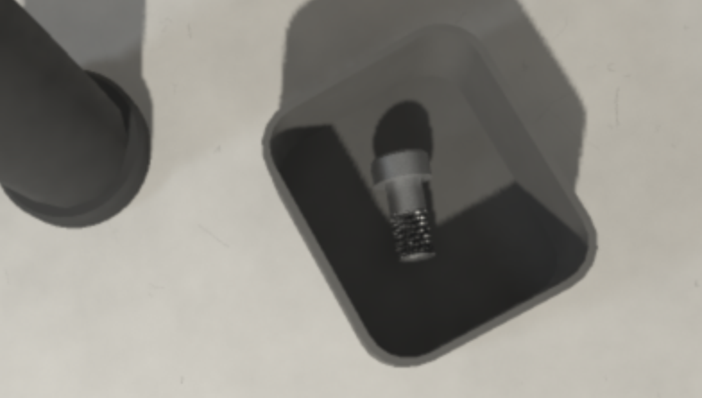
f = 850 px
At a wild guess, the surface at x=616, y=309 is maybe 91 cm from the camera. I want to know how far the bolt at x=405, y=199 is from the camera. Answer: About 45 cm
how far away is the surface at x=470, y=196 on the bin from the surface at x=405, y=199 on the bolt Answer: About 4 cm
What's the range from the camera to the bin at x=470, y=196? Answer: About 48 cm
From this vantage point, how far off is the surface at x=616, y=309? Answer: About 47 cm
